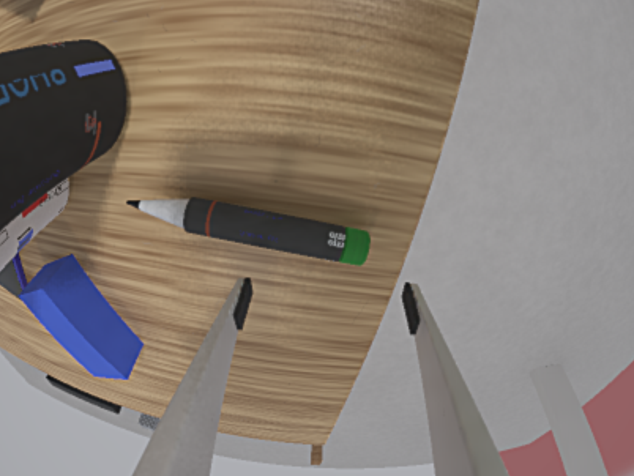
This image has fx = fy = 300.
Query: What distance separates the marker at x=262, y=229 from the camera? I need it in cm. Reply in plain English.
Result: Its depth is about 11.2 cm.
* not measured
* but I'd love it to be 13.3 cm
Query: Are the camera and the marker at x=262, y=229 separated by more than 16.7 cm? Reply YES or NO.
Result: NO.
